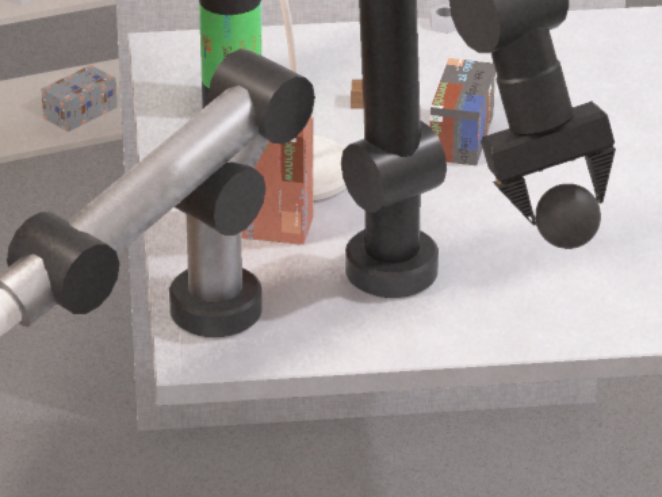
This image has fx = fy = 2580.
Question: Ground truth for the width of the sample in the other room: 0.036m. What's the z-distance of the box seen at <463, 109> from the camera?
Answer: Approx. 3.09m.

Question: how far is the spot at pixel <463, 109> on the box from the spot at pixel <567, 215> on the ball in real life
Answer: Approx. 0.53m.

